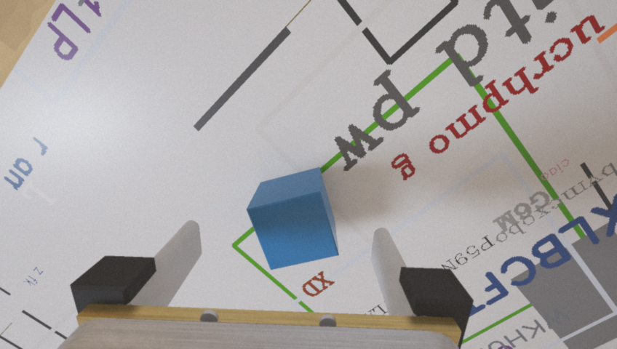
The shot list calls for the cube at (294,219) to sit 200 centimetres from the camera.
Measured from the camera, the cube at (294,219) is 15 centimetres away.
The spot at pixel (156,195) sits 19.4 centimetres from the camera.
